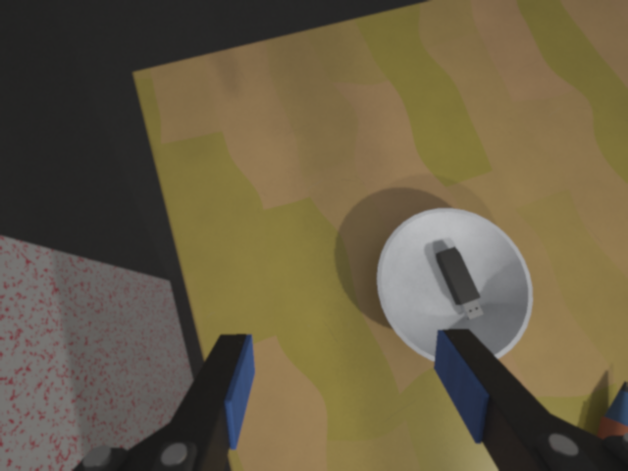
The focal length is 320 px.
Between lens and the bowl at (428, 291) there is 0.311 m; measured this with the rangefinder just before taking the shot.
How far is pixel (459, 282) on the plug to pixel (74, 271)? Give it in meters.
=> 0.898
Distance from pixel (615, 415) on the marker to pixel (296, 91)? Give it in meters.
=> 0.444
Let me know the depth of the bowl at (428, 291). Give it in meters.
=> 0.311
